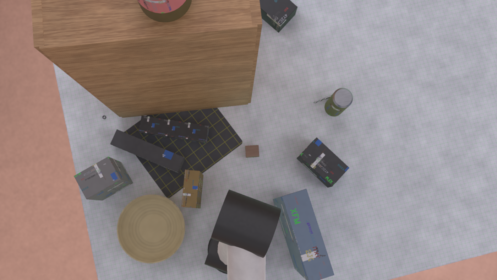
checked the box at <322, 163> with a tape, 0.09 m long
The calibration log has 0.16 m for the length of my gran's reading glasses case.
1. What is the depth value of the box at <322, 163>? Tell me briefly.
That's 1.06 m.
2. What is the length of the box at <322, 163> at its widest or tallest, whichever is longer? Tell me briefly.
The stated value is 0.09 m.
